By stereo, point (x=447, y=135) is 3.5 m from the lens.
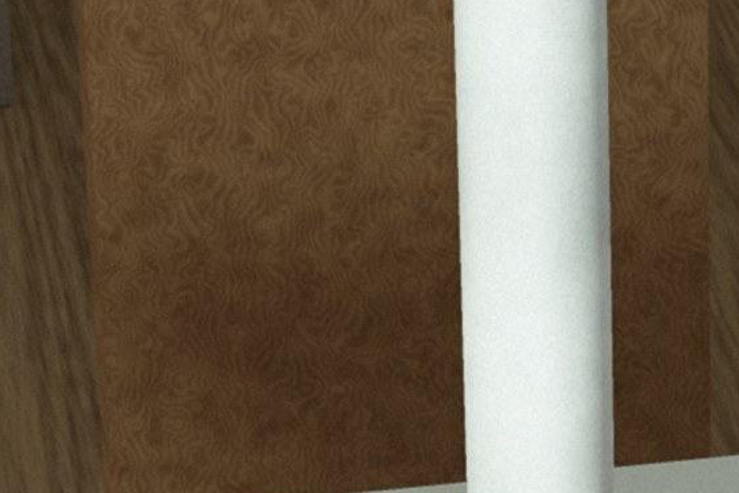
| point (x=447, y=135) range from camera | 3.5 m |
